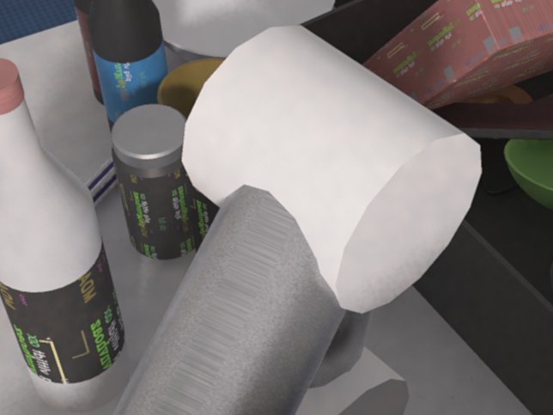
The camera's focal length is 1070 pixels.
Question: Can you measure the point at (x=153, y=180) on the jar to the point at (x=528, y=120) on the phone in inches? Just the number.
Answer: 12

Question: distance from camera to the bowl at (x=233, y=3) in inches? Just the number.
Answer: 43.9

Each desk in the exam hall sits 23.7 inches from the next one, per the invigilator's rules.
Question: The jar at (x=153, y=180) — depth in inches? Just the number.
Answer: 32.3

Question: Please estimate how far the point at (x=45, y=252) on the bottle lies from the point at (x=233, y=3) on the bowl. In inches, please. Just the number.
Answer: 20.4

